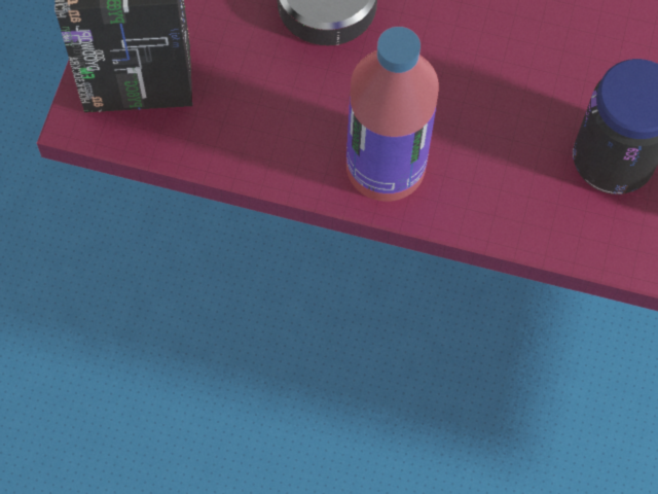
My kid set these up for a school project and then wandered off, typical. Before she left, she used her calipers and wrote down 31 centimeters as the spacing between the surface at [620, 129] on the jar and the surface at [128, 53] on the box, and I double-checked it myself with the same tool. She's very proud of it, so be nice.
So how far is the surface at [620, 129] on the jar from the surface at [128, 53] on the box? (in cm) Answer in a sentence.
The surface at [620, 129] on the jar and the surface at [128, 53] on the box are 31 centimeters apart.
